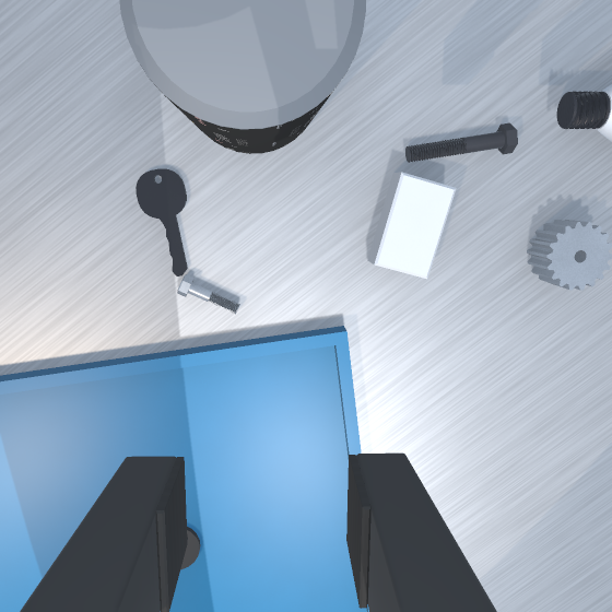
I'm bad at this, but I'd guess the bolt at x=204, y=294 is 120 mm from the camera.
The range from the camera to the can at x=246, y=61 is 149 mm.
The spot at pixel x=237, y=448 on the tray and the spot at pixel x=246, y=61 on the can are 208 mm apart.
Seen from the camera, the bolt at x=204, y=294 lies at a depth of 276 mm.
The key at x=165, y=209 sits 270 mm from the camera.
